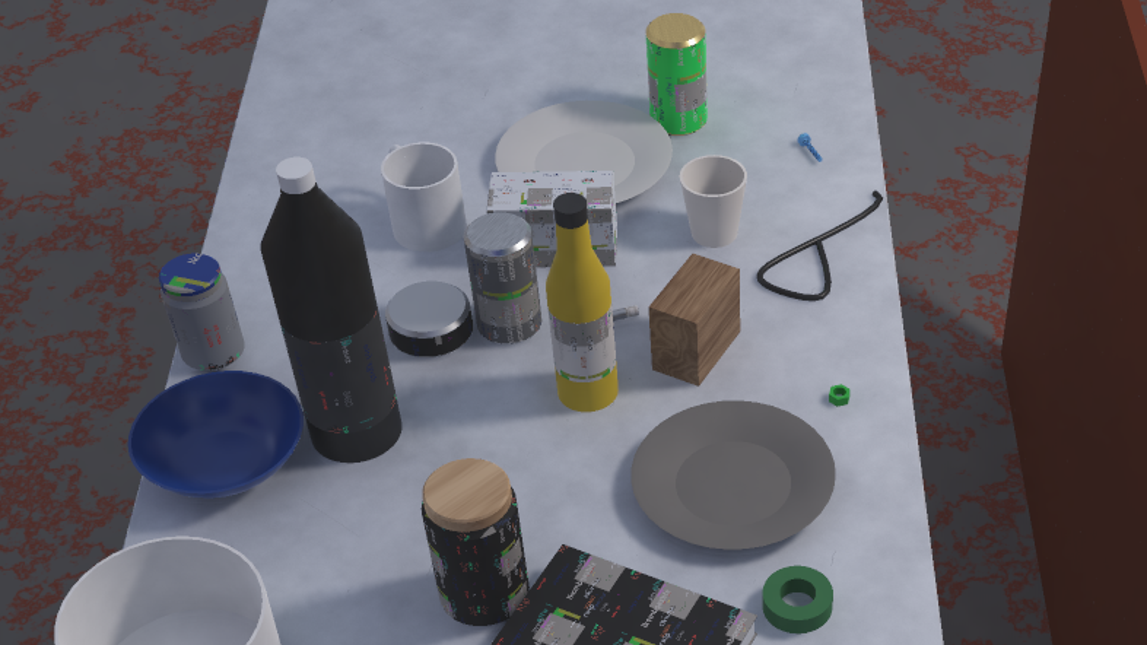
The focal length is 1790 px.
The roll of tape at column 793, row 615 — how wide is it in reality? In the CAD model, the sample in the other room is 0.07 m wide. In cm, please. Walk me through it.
Depth ≈ 156.5 cm
Edge pixels: (763, 599), (832, 599)
Span in pixels = 832 − 763 = 69 px
Actual span = depth × span in pixels ÷ focal length = 156.5 × 69 ÷ 1790 = 6.0 cm
